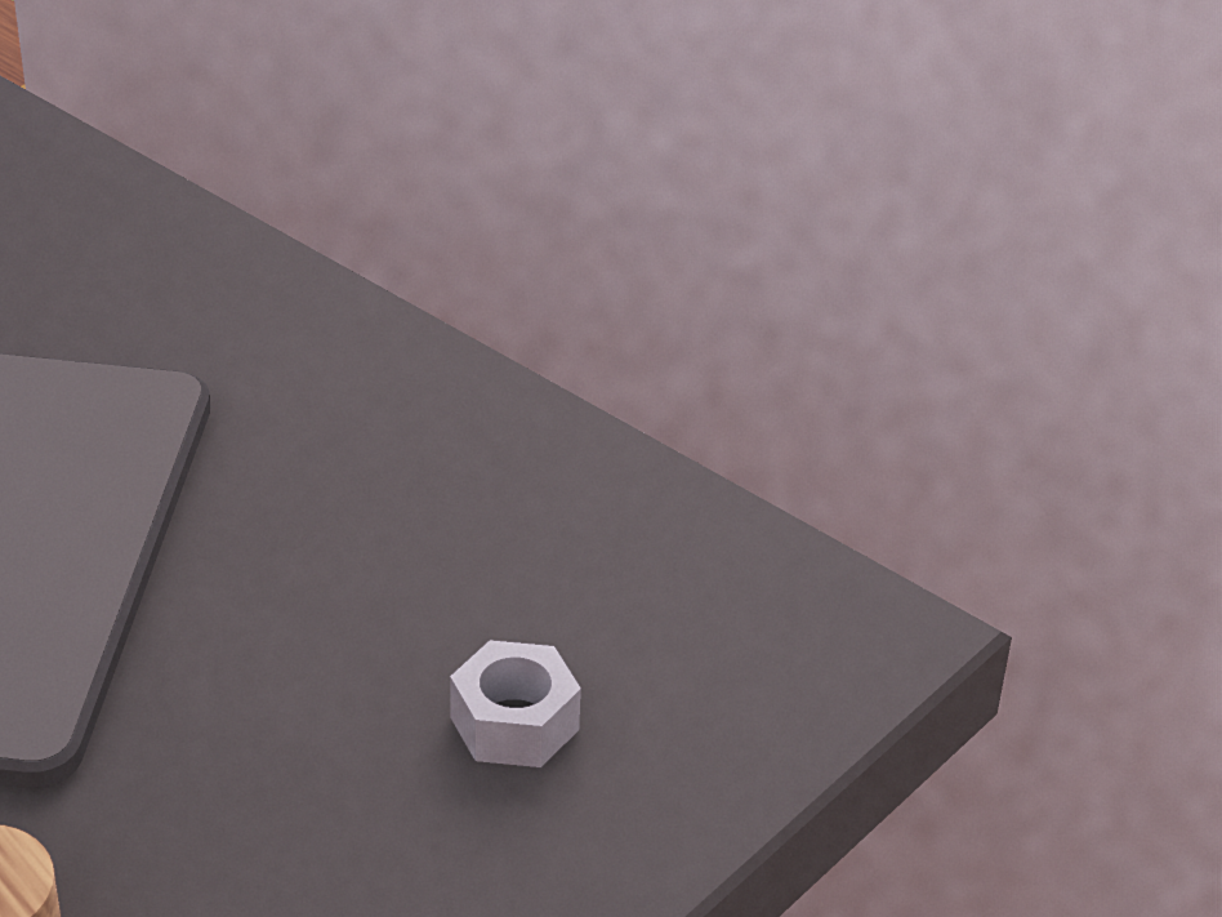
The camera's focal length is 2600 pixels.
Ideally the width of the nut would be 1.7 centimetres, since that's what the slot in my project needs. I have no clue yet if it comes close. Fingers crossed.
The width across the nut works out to 2.9 centimetres.
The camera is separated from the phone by 62.3 centimetres.
